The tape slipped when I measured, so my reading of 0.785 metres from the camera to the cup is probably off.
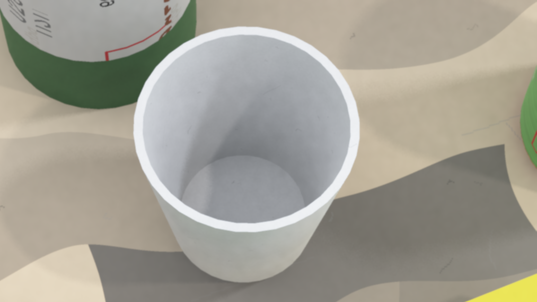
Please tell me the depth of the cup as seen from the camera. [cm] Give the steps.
Actual size ≈ 7.5 cm
Edge pixels: (142, 89), (330, 202)
Size in the image = √((330 − 142)² + (202 − 89)²) = 219 px
Focal length ≈ 1710 px
Distance = focal length × actual size ÷ size in the image = 1710 × 7.5 ÷ 219 = 58.6 cm
